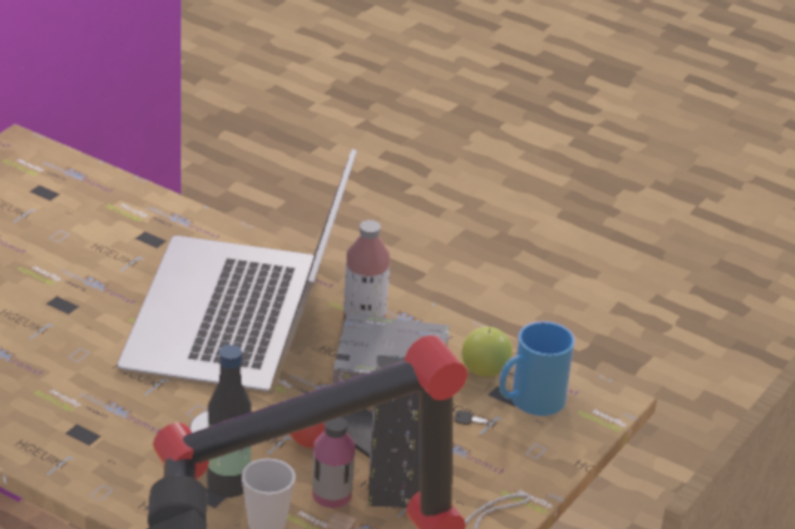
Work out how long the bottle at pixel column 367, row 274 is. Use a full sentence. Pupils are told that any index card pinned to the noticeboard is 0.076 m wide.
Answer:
The overall length of the bottle at pixel column 367, row 274 works out to 0.15 m.
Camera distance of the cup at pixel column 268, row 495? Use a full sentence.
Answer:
The cup at pixel column 268, row 495 sits 2.86 m from the camera.
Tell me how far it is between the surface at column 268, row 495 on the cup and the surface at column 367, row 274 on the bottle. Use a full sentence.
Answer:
A straight line from the surface at column 268, row 495 on the cup to the surface at column 367, row 274 on the bottle would be 0.5 m long.
